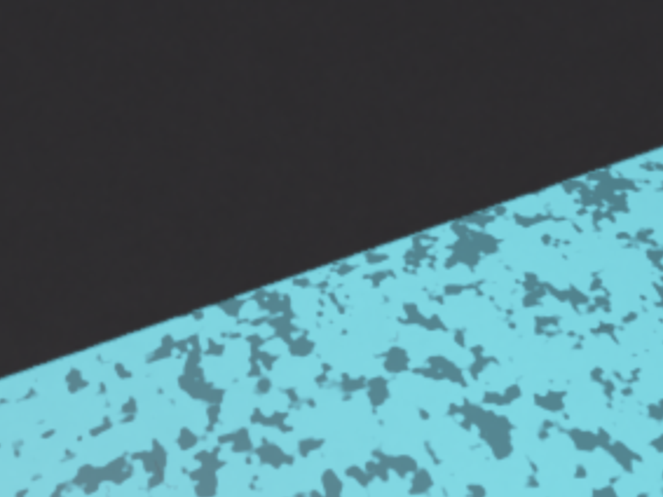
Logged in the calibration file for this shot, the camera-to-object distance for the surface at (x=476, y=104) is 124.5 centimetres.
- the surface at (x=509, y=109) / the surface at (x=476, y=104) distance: 4.4 centimetres
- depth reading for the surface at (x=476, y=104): 124.5 centimetres
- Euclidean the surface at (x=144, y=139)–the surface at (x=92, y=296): 25.2 centimetres
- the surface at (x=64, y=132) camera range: 116.3 centimetres
